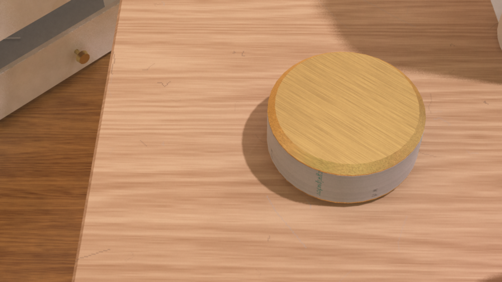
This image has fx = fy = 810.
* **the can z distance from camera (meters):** 0.422
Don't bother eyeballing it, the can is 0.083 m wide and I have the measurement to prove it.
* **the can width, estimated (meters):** 0.083
